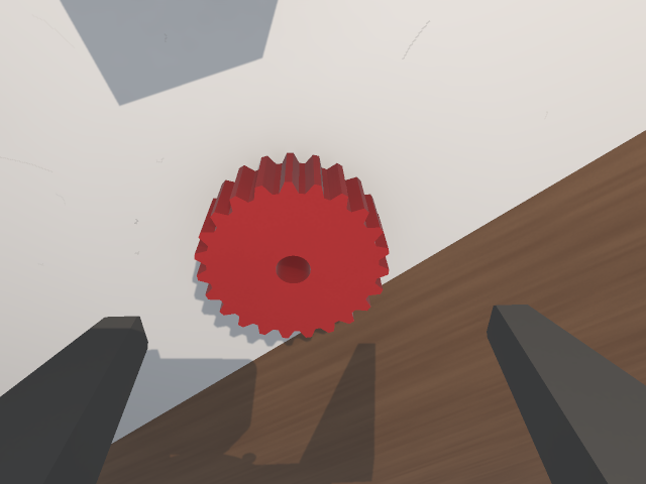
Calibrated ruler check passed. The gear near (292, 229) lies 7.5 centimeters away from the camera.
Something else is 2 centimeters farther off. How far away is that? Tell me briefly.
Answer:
Going by the figure you gave, it's 9.5 centimeters.
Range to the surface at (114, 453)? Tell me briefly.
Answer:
The z-distance from the camera to the surface at (114, 453) is 13.3 centimeters.
